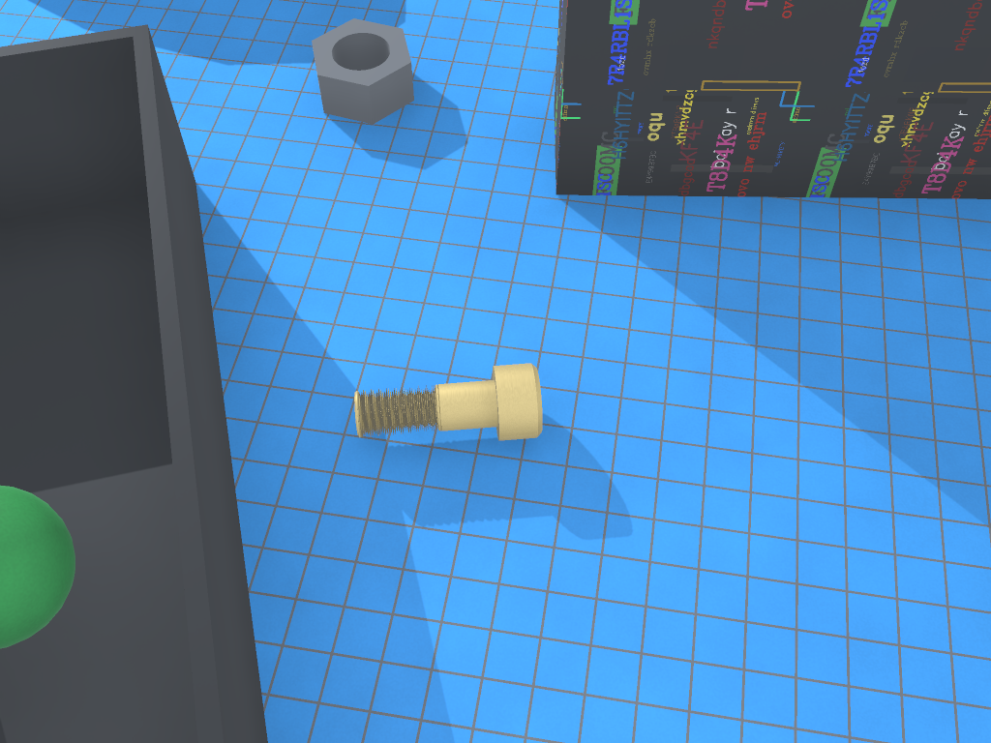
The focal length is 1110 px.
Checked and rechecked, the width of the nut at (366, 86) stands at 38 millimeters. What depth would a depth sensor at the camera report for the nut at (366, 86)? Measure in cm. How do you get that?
Real span = 3.8 cm, as given
Edges: (317, 79), (410, 63)
Apparent span = sqrt((410 - 317)^2 + (79 - 63)^2) = 94 px
Distance from the camera = focal length * real span / apparent span = 1110 * 3.8 / 94 = 44.9 cm
